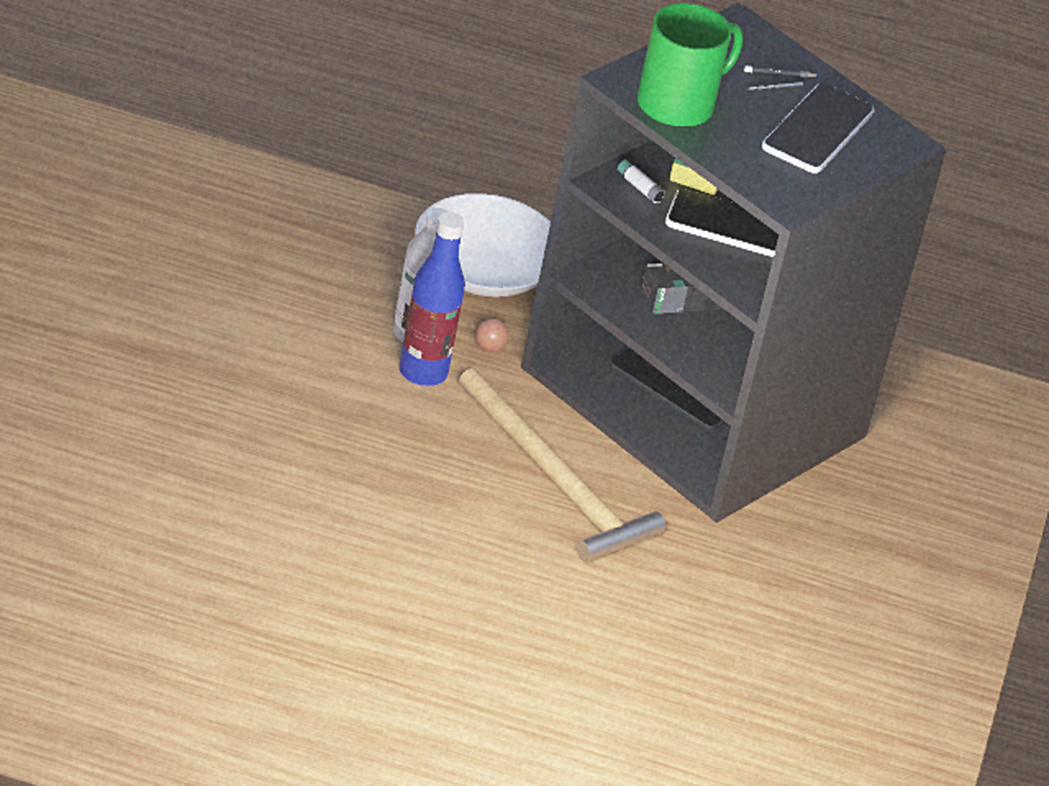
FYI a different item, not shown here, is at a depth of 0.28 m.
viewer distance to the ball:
5.02 m
